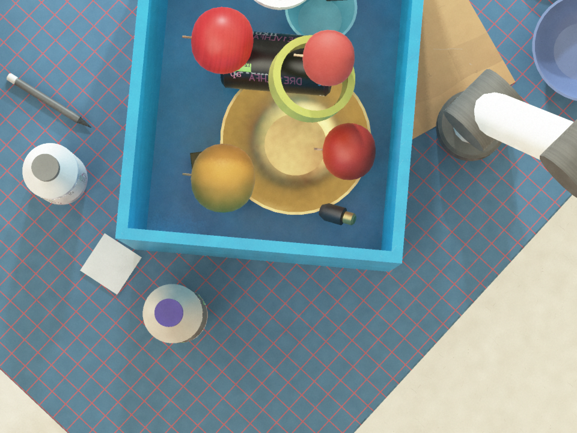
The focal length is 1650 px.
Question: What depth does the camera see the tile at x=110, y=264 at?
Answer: 1.94 metres.

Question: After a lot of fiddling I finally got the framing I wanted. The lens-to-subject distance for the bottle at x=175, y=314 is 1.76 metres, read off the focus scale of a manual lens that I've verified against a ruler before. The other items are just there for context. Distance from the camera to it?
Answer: 1.76 metres.

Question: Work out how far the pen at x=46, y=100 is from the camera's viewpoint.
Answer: 1.96 metres.

